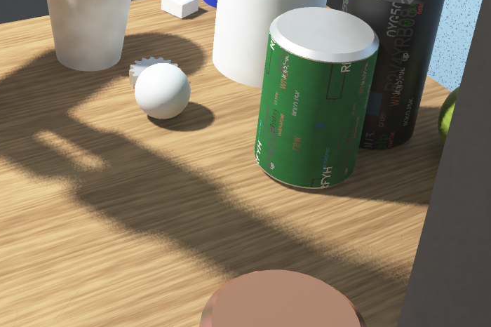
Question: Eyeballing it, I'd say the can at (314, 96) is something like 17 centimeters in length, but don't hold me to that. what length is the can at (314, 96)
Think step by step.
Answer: Distance: about 58.9 cm
Edge pixels: (299, 187), (329, 9)
Size in the image = sqrt((329 - 299)^2 + (187 - 9)^2) = 181 px
Focal length: about 850 px
Physical size = distance * size in the image / focal length = 58.9 * 181 / 850 = 12.5 cm
